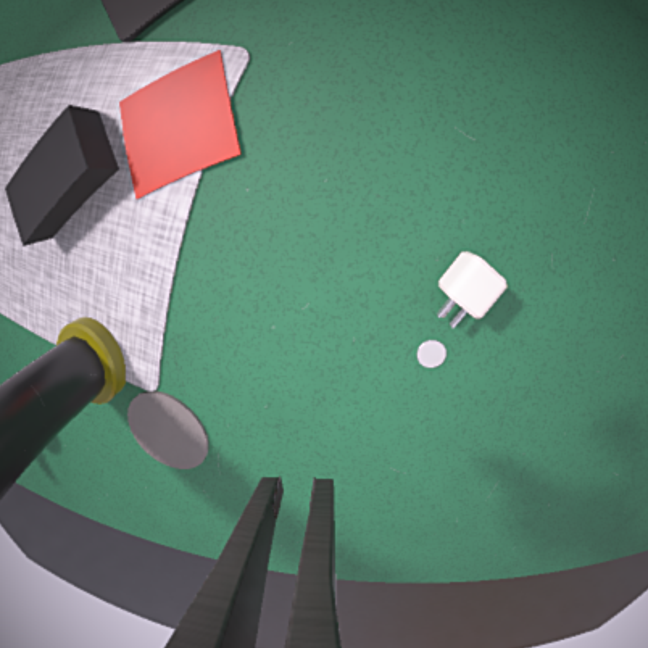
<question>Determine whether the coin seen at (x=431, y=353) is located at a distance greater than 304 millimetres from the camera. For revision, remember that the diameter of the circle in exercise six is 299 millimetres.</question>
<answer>No</answer>
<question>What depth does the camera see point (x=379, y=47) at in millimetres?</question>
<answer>Roughly 183 millimetres</answer>
